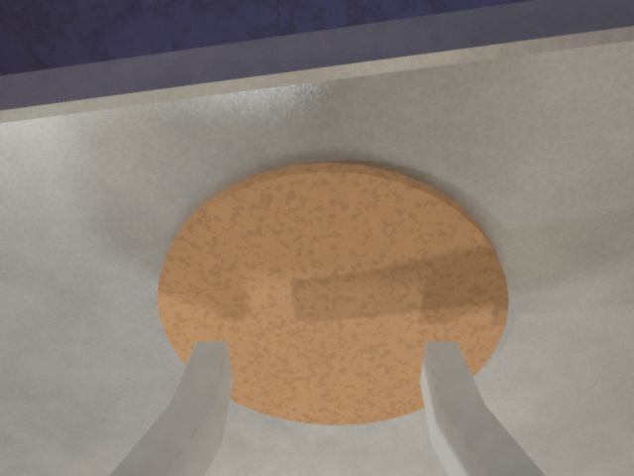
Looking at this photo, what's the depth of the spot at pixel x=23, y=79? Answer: 13.1 cm
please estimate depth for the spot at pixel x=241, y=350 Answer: 14.8 cm
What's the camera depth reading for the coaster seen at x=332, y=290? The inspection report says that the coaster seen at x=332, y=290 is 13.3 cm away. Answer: 13.3 cm
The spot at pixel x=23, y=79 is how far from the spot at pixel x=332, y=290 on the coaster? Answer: 9.1 cm
